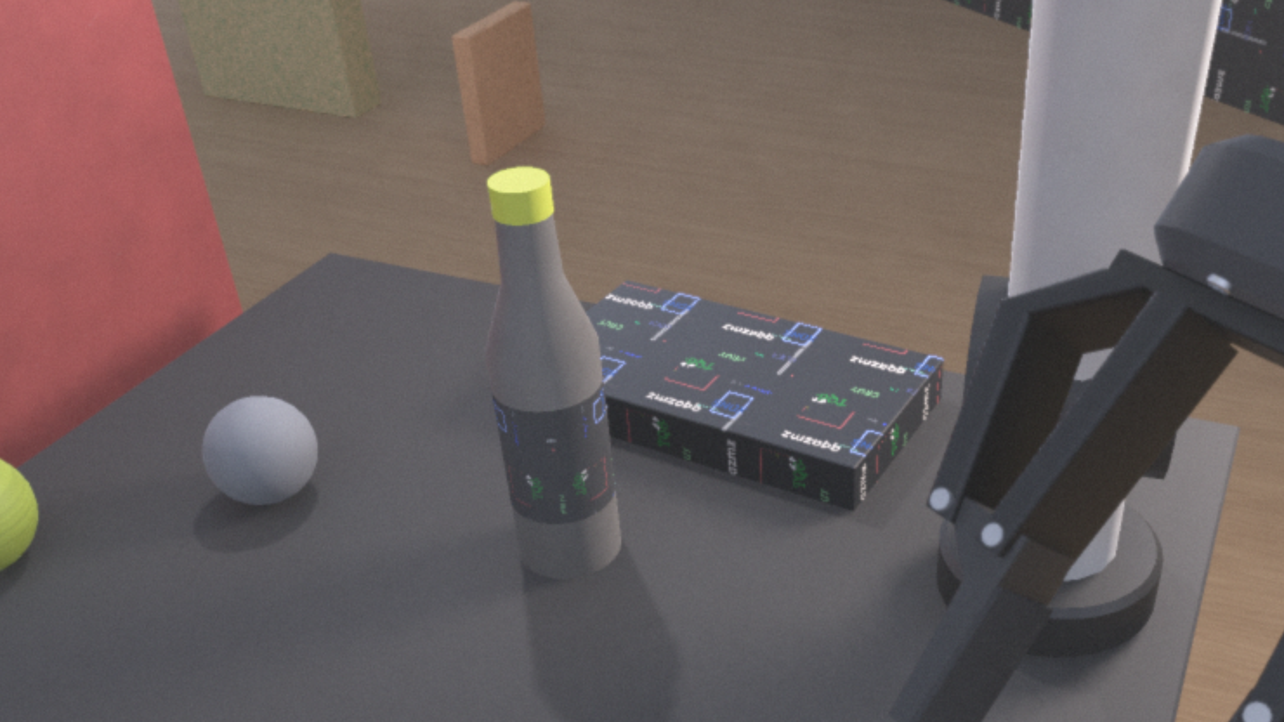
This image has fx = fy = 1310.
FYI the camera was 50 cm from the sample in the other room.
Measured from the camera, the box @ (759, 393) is 84.3 cm away.
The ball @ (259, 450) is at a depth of 77.5 cm.
